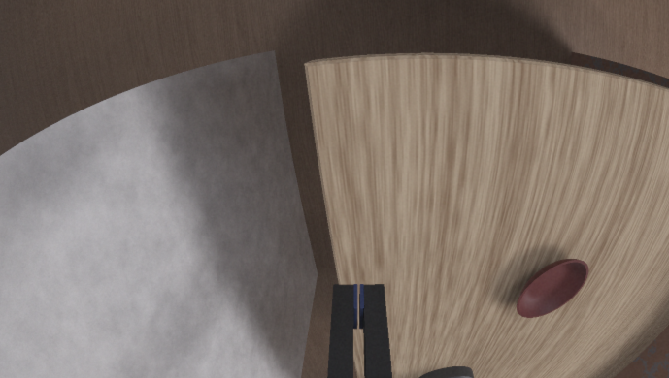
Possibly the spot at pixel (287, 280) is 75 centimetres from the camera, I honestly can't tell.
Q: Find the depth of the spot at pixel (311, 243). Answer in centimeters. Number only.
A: 142.6
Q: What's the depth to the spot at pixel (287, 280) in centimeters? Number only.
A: 101.3
